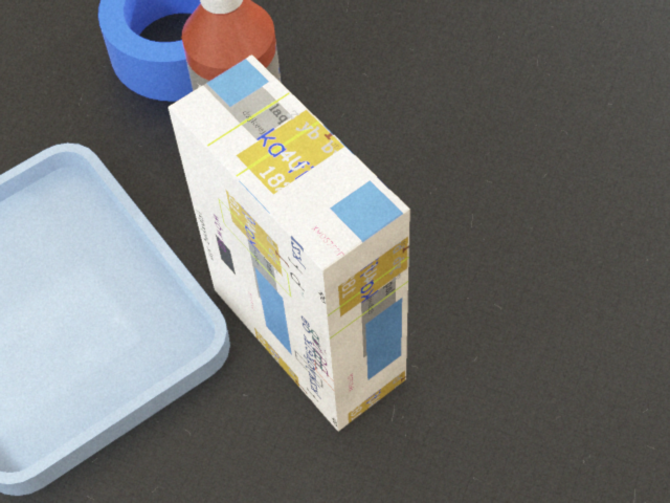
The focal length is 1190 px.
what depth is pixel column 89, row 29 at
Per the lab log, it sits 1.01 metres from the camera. 1.01 metres.
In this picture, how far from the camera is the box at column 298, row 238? 0.637 metres.
